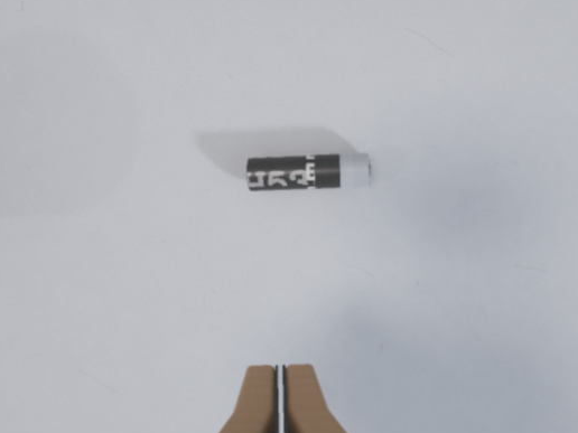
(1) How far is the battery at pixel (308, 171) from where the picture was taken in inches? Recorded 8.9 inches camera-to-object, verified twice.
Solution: 8.9 inches
